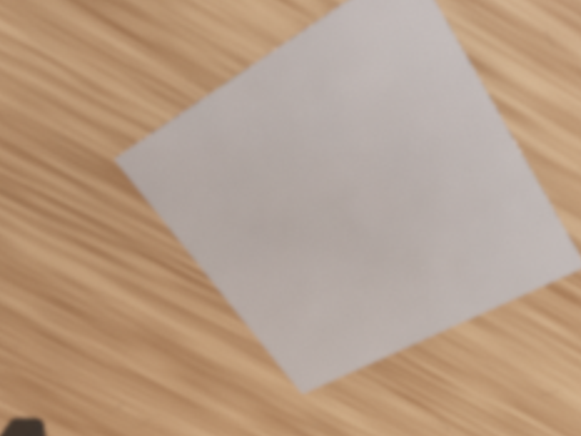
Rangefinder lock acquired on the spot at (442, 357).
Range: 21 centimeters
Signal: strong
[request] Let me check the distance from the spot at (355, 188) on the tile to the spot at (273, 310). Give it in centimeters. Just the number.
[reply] 4.1
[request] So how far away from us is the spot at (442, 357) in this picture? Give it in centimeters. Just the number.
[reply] 21
